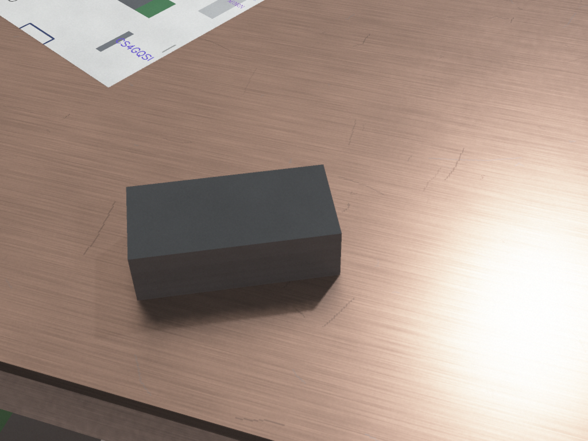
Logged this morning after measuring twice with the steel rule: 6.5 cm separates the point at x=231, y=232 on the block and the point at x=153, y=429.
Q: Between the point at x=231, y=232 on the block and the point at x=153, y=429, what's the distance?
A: 6.5 cm
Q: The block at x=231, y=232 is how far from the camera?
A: Approximately 26.9 cm
